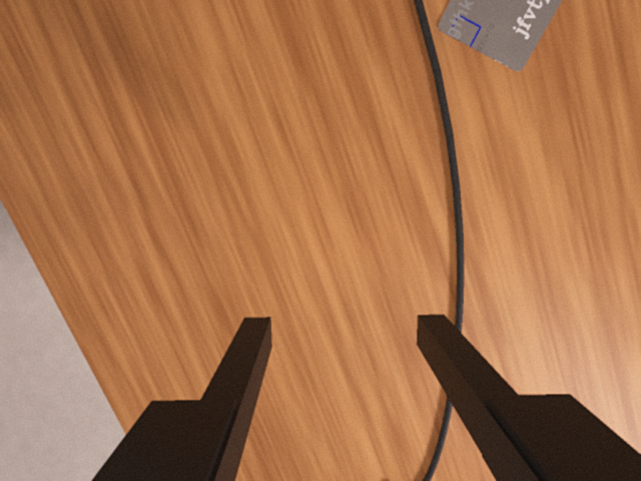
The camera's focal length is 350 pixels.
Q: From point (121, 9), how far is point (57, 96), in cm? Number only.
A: 6.5
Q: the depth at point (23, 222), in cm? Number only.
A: 22.8
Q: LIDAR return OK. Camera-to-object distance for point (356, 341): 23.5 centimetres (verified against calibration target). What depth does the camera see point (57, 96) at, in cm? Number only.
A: 21.2
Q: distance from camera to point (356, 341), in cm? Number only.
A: 23.5
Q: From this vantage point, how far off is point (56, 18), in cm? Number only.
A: 20.3
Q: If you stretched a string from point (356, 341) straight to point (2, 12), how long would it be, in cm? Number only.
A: 29.4
